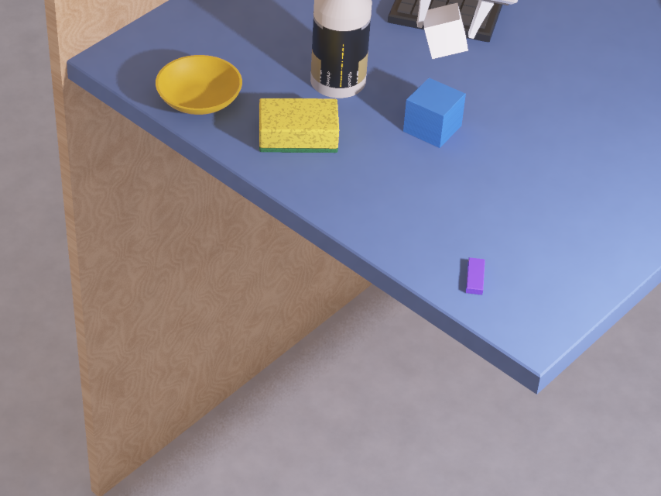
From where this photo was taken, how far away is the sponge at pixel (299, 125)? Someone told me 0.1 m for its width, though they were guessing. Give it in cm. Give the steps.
Real size ≈ 9.0 cm
Opposite edges: (259, 125), (338, 125)
Apparent size = 338 − 259 = 79 px
Focal length ≈ 1600 px
Distance from the camera = focal length × real size / apparent size = 1600 × 9.0 / 79 = 182.3 cm
